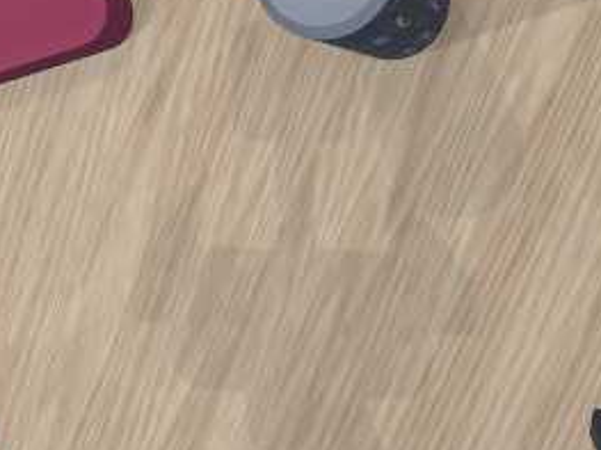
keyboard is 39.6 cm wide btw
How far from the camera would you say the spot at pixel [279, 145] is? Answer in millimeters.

483

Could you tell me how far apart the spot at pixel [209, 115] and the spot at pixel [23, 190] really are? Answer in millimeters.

118

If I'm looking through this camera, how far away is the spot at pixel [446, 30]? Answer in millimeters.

454

